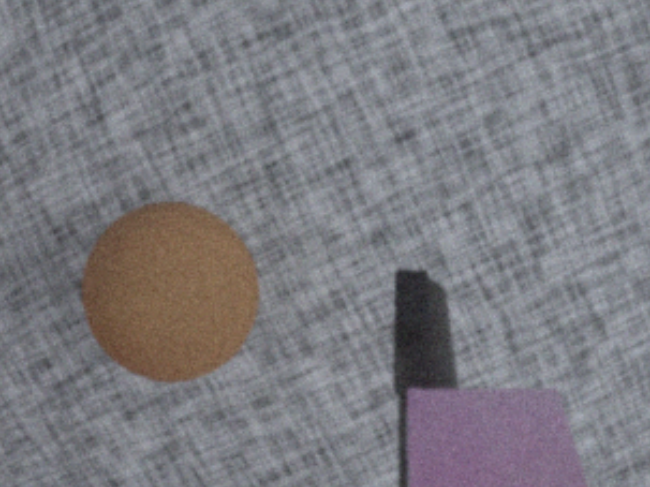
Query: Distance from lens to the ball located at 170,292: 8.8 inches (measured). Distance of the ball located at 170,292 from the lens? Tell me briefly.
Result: The camera is 8.8 inches from the ball located at 170,292.
